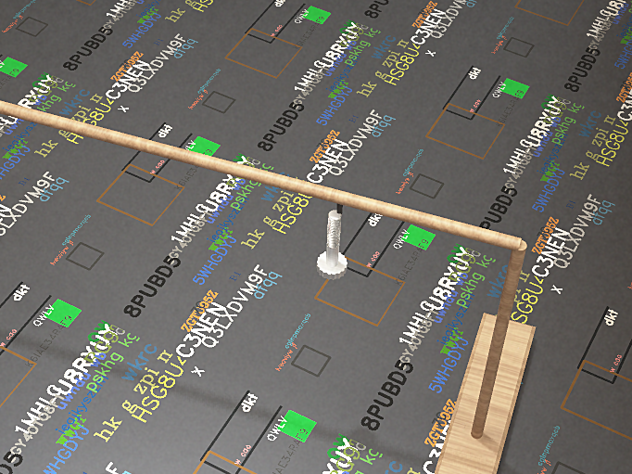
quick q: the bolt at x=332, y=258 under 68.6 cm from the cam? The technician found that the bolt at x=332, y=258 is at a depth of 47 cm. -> Yes
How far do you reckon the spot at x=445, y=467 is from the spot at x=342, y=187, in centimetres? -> It comes to 16.7 cm.
